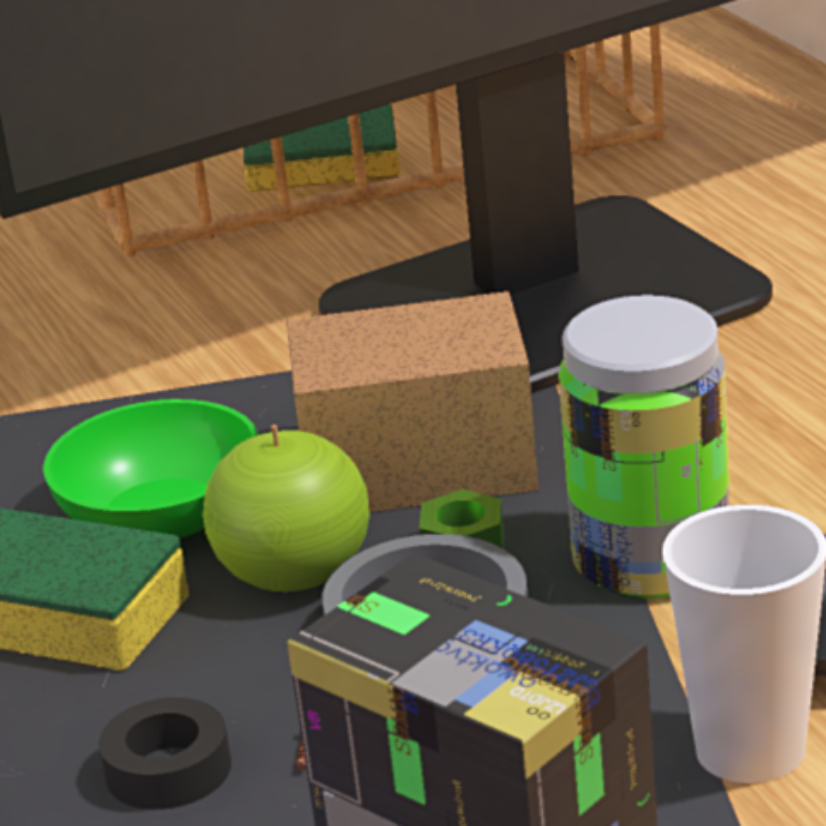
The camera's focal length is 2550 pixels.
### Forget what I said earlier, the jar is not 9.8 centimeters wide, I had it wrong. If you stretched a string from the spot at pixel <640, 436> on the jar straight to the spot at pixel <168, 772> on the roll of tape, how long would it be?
roughly 25.5 centimeters

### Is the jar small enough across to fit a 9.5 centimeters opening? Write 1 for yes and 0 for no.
1

